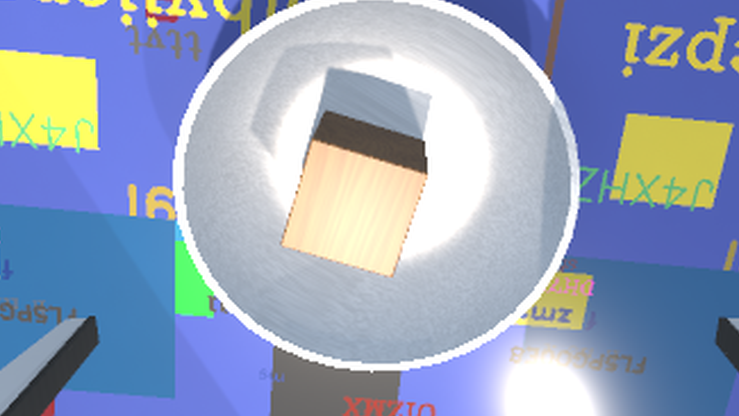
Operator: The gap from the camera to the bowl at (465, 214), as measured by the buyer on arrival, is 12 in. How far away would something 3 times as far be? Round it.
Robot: 36 in
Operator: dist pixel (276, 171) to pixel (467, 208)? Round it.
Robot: ~4 in
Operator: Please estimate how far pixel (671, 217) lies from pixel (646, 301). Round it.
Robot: ~2 in
